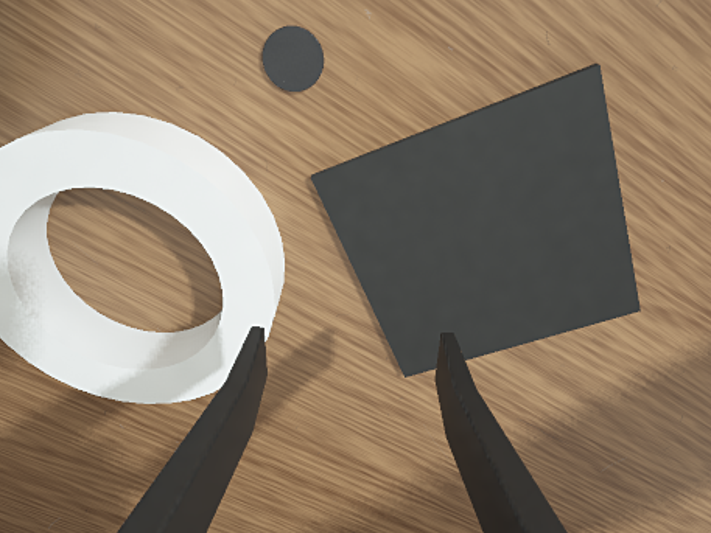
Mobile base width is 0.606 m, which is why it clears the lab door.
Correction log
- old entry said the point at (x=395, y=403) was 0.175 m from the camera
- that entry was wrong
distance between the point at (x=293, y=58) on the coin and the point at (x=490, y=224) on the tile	0.09 m
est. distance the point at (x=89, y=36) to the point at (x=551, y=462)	0.267 m
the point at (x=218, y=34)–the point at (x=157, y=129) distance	0.036 m
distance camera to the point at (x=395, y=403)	0.233 m
